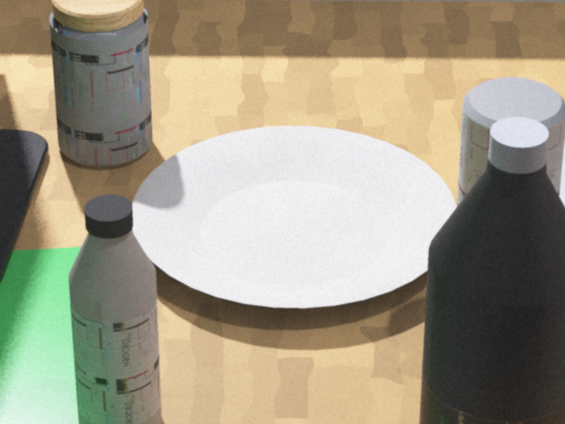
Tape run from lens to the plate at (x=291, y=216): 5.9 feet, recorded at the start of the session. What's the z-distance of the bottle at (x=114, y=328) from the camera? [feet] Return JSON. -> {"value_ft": 4.8}
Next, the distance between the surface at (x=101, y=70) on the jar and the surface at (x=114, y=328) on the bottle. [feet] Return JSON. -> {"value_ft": 1.3}
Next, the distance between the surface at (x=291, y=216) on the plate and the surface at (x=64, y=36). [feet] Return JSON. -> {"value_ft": 0.9}
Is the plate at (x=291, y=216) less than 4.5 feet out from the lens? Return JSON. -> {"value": false}
